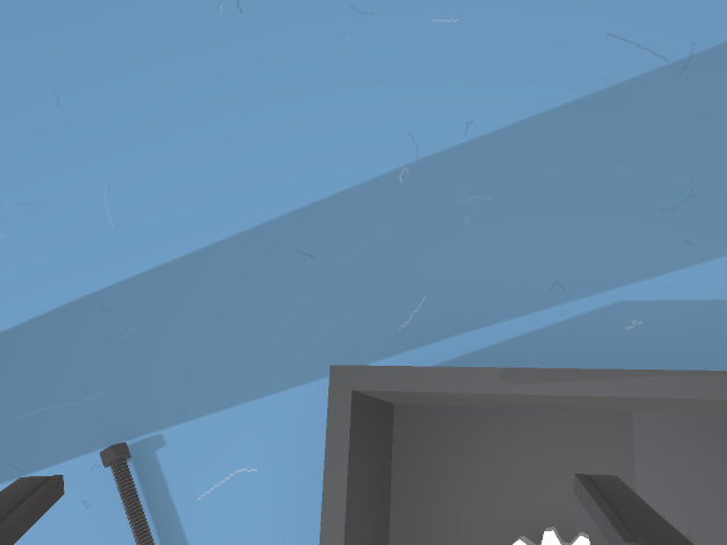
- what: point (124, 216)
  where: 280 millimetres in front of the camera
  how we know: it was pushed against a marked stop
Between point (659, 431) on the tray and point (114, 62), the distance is 253 millimetres.
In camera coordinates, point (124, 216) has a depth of 280 millimetres.
